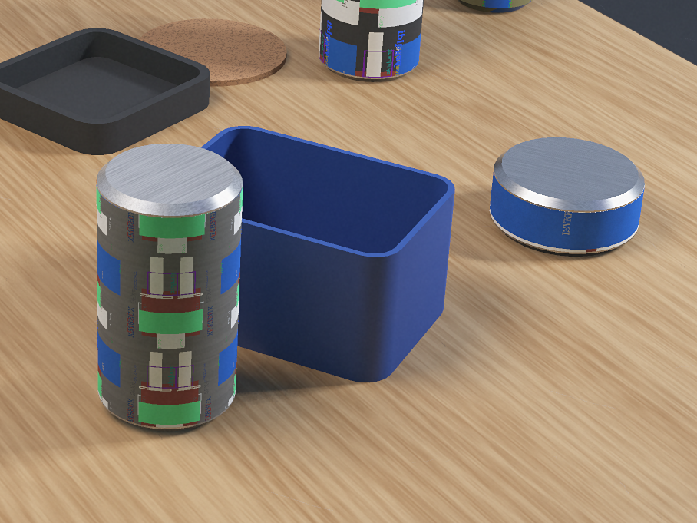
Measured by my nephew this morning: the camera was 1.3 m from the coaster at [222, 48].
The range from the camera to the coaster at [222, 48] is 1.3 m.
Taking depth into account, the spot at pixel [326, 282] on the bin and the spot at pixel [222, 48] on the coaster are 0.38 m apart.
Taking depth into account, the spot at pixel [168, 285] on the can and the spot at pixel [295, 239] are 0.09 m apart.
